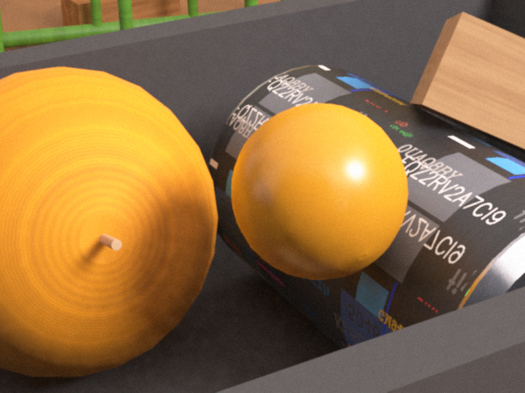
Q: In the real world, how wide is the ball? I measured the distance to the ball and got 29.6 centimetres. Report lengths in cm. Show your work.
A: Distance = 29.6 cm (given)
Edges: (257, 129), (382, 254)
Size in the image = √((382 − 257)² + (254 − 129)²) = 177 px
Focal length ≈ 1160 px
True size = distance × size in the image / focal length = 29.6 × 177 / 1160 = 4.5 cm
